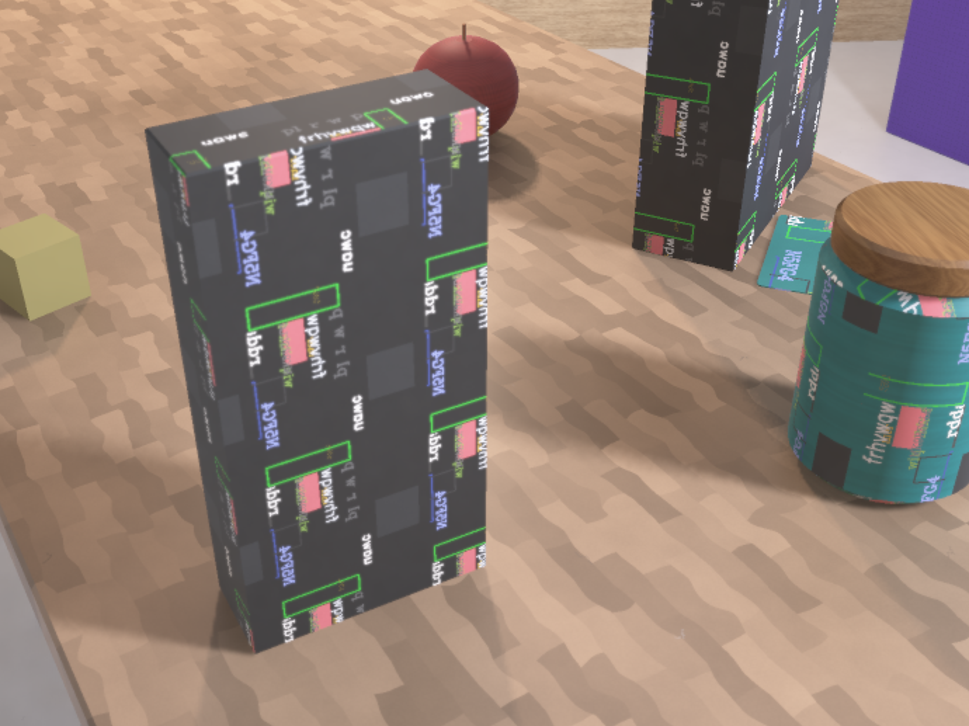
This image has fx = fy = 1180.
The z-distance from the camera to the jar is 42.4 centimetres.
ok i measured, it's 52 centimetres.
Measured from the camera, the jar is 52 centimetres away.
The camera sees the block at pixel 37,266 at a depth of 74.1 centimetres.
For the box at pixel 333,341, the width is 12.1 centimetres.
